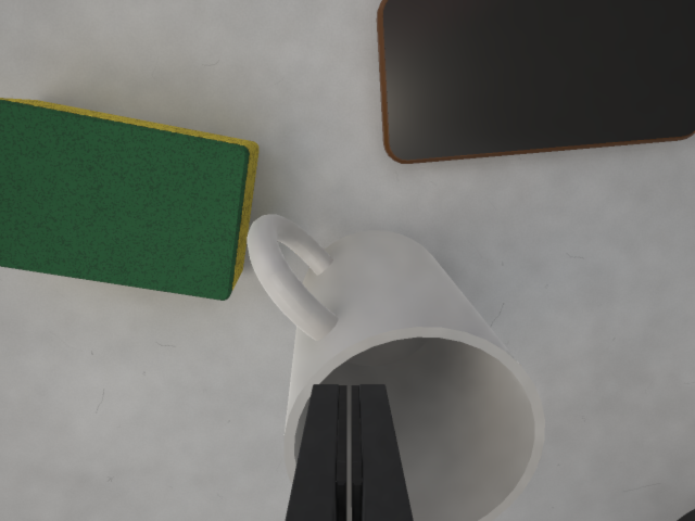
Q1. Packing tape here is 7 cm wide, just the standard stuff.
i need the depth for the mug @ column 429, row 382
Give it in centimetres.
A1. 21.4 cm

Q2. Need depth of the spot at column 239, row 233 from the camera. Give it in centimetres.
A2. 19.4 cm

